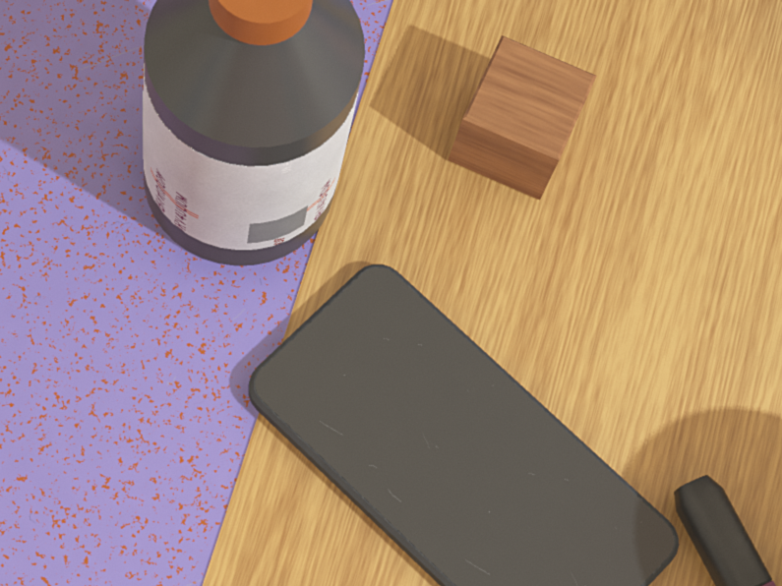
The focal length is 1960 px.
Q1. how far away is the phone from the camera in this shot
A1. 645 mm

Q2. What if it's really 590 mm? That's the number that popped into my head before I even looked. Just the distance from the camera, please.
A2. 645 mm

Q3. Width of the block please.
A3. 35 mm

